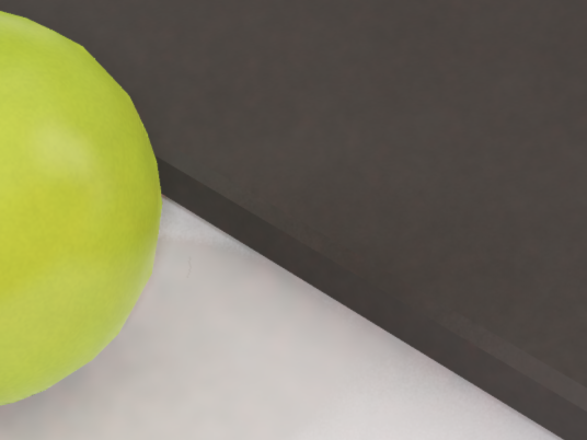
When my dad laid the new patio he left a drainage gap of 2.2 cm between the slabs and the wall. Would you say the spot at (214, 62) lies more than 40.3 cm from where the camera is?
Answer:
no
